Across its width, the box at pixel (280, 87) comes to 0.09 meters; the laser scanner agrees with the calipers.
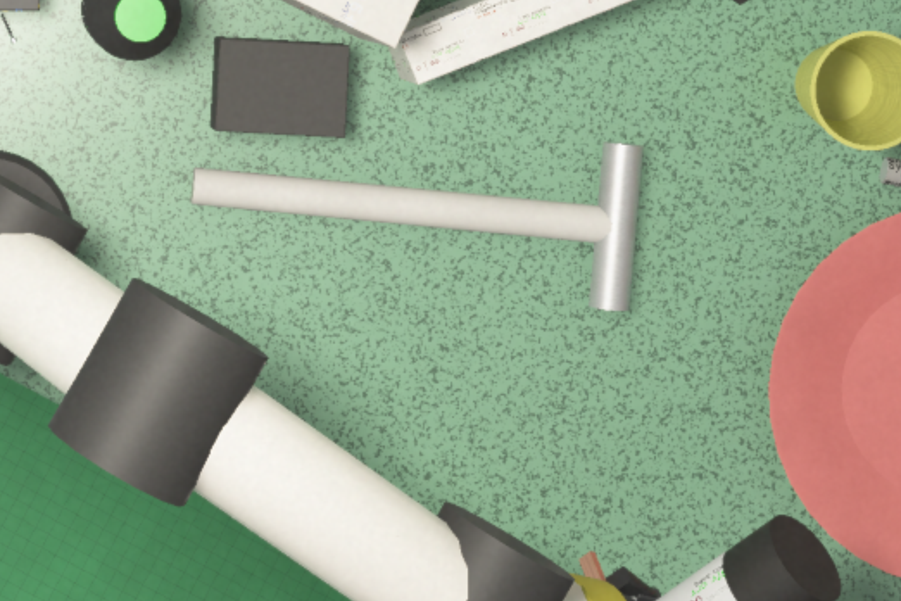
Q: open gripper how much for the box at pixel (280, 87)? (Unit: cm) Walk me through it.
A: Real span: about 9.0 cm (your figure)
There's nothing to calculate: the width is 9.0 cm.
